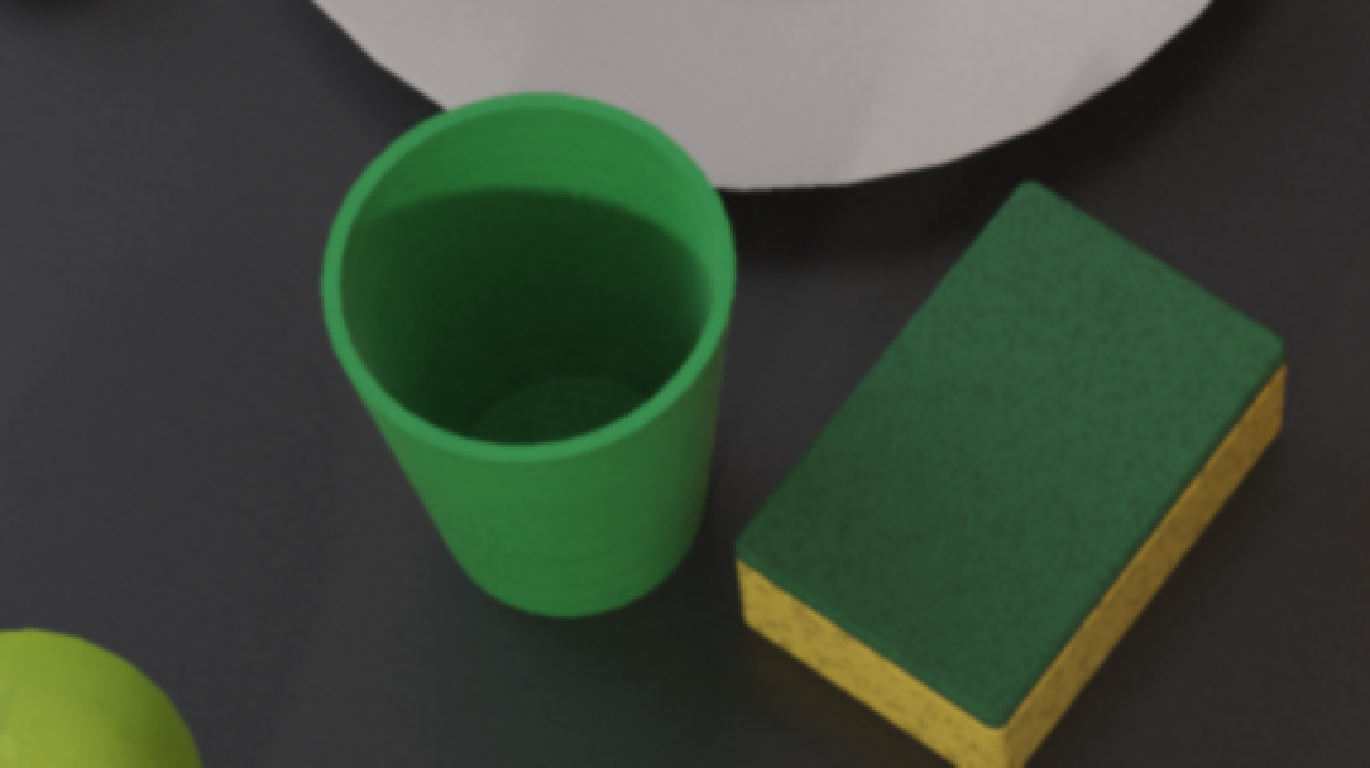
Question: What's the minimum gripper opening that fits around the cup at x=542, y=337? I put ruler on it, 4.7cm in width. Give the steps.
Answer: Physical size ≈ 4.7 cm (from the question)
So the width is 4.7 cm.
